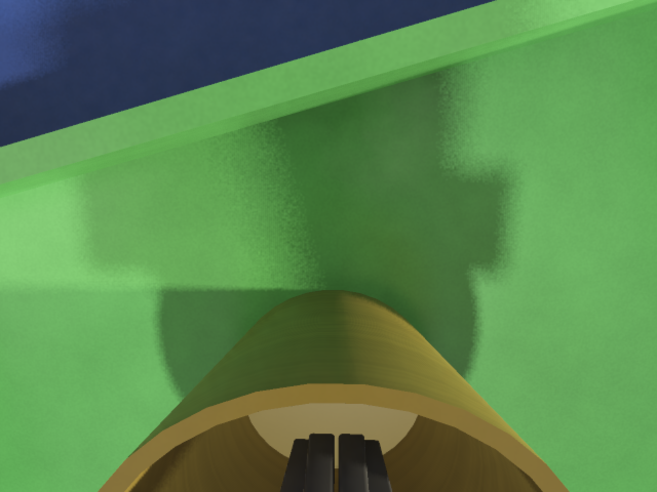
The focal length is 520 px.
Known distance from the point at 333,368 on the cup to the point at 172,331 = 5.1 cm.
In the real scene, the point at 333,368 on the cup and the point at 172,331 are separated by 5.1 cm, point to point.
